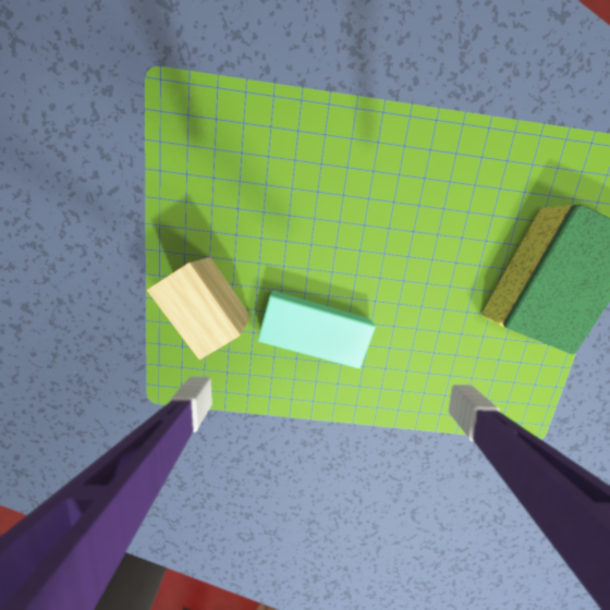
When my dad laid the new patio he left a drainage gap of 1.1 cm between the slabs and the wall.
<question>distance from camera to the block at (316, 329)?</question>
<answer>Close to 20.9 cm.</answer>
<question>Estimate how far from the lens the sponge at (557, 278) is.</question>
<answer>Somewhere near 19.2 cm.</answer>
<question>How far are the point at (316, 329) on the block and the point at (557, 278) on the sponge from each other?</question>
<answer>Looks like 16.2 cm.</answer>
